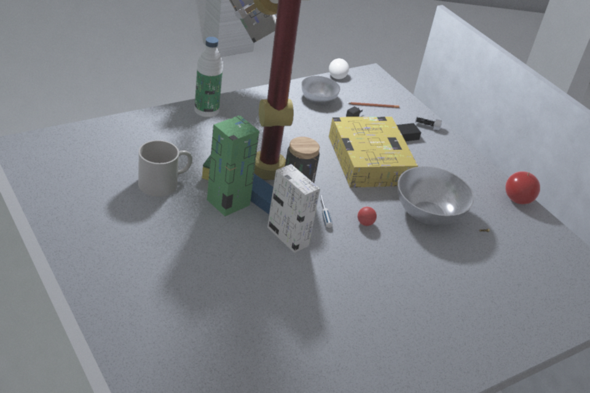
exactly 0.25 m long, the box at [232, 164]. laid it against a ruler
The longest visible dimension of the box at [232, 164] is 0.25 m.
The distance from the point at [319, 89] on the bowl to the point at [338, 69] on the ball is 0.11 m.
